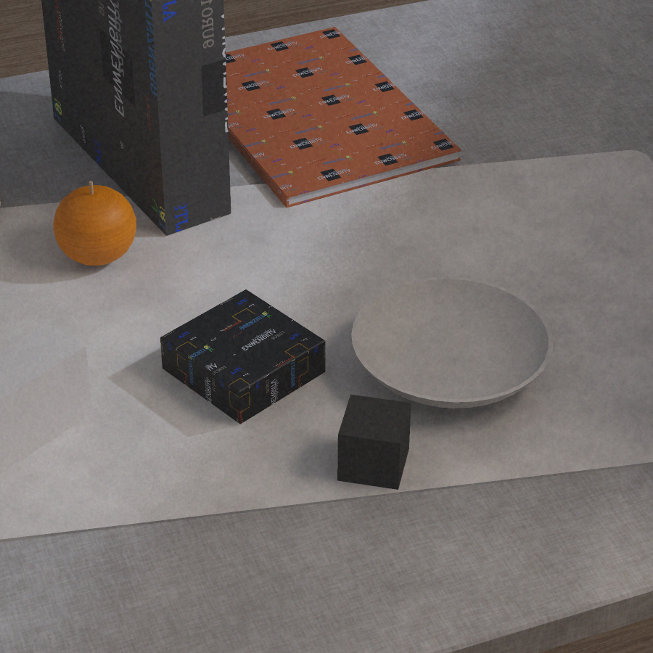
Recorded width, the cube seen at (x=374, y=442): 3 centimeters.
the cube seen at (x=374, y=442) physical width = 3 centimeters.
